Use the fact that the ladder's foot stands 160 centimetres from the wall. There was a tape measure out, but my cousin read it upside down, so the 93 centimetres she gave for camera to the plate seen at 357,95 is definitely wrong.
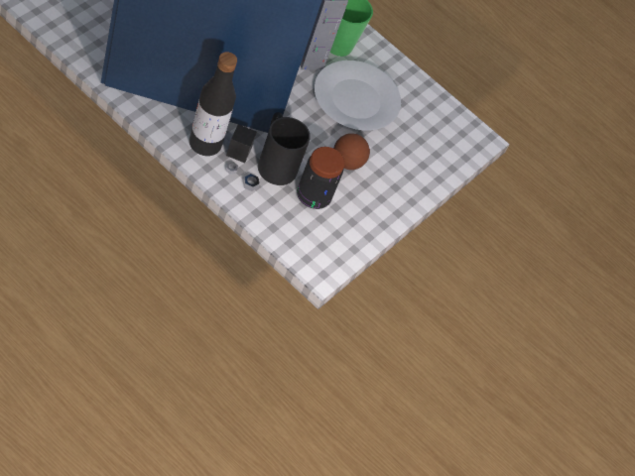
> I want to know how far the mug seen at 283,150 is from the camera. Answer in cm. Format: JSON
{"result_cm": 240}
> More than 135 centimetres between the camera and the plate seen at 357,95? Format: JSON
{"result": true}
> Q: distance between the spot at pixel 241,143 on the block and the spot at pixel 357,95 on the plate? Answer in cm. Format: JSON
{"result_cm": 30}
